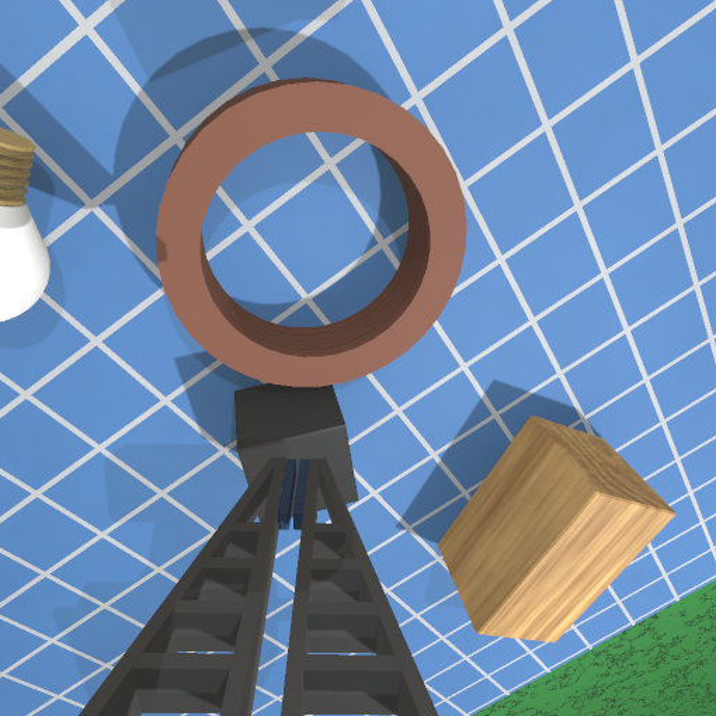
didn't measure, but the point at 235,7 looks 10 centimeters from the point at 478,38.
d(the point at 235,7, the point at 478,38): 8 centimeters
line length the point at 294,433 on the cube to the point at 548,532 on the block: 12 centimeters
